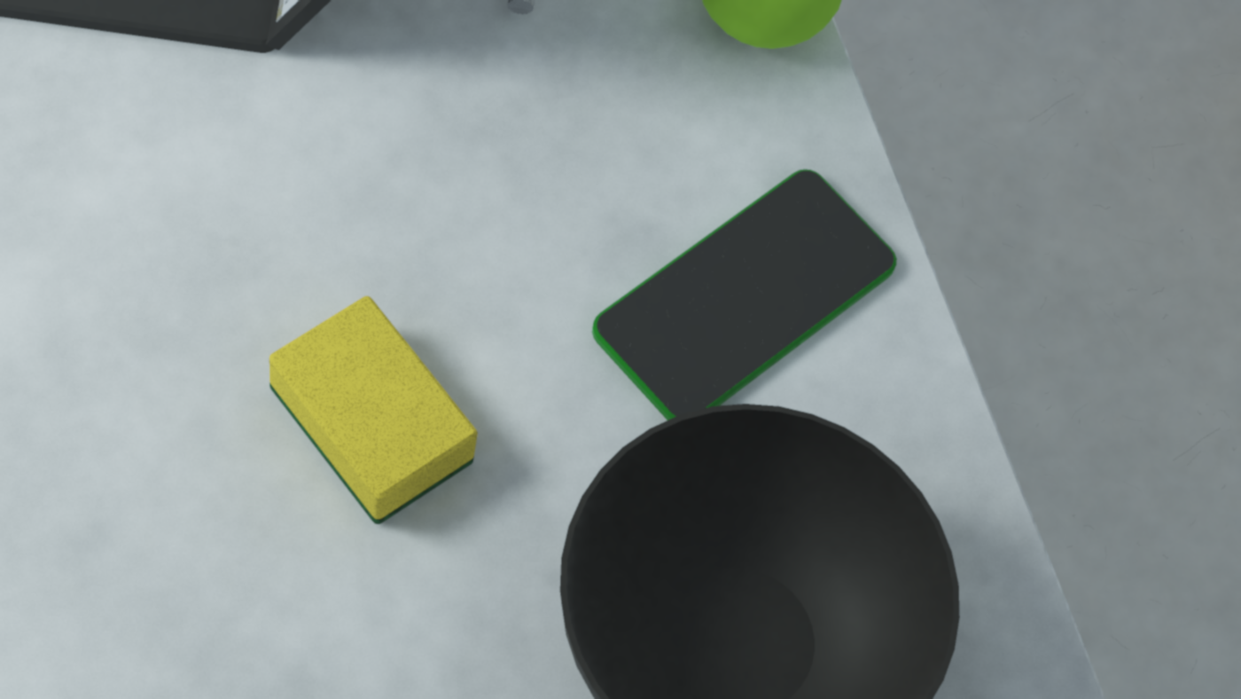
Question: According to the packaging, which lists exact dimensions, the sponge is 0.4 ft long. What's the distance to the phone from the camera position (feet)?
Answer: Approximately 5.6 ft

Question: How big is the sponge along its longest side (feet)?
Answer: 0.4 ft

